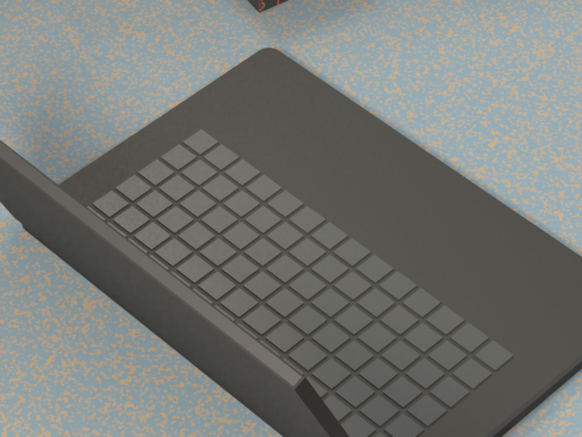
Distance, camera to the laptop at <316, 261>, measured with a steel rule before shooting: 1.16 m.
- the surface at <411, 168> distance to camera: 1.21 m
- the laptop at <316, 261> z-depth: 1.16 m
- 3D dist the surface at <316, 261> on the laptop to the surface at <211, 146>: 0.1 m
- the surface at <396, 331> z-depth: 1.13 m
